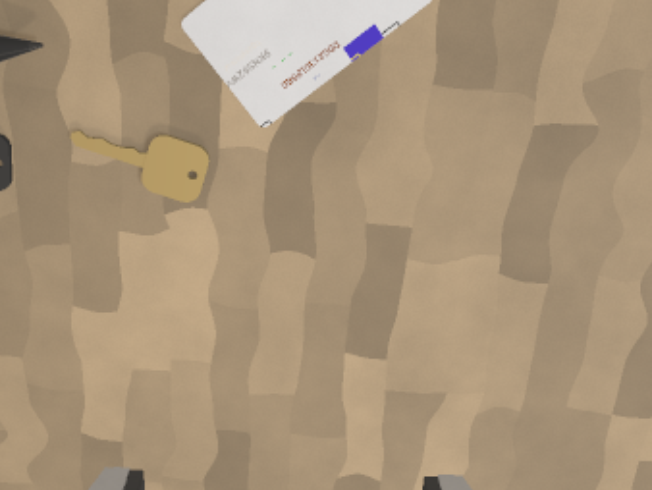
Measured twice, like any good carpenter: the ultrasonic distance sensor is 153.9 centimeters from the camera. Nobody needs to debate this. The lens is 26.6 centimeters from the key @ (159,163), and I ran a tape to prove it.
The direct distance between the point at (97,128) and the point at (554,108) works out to 15.7 centimeters.
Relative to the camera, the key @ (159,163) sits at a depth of 26.6 centimeters.
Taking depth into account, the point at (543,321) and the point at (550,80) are 9.1 centimeters apart.
